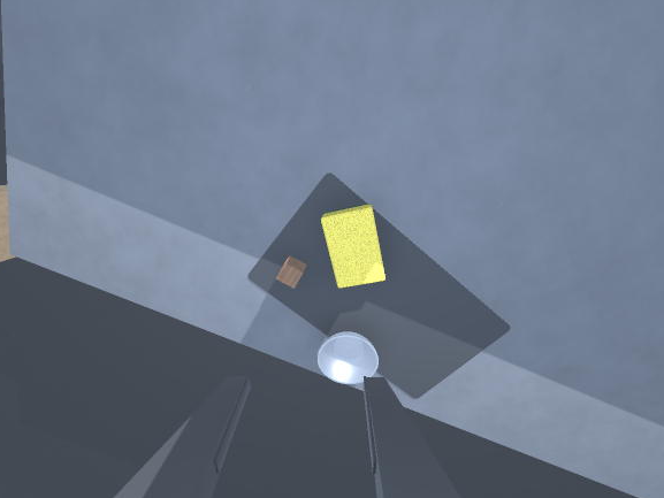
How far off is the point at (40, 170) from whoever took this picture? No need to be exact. I'd estimate 0.42 metres.
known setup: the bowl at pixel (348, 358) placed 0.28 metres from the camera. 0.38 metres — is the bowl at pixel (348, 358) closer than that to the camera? yes
